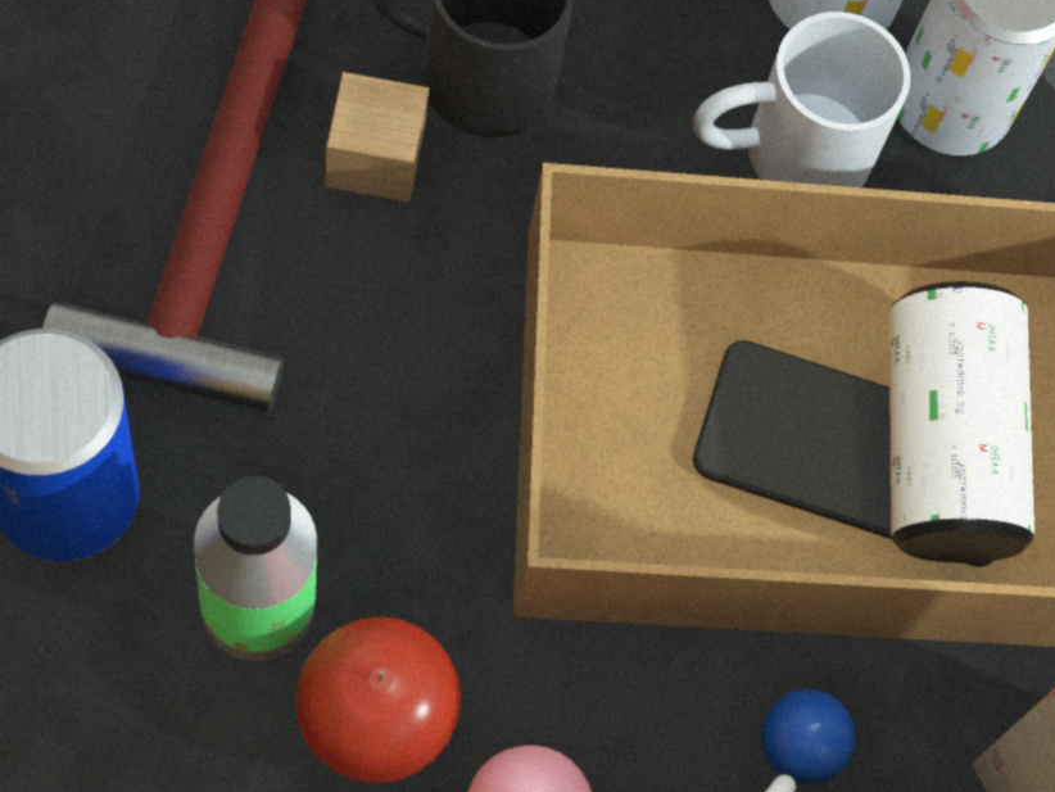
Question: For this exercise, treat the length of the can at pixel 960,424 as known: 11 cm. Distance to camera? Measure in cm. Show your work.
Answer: Physical span ≈ 11.0 cm (your figure)
Edge pixels: (960, 281), (962, 562)
Apparent span = √((962 − 960)² + (562 − 281)²) = 281 px
Focal length ≈ 2350 px
Distance from the camera = focal length × physical span / apparent span = 2350 × 11.0 / 281 = 92.0 cm
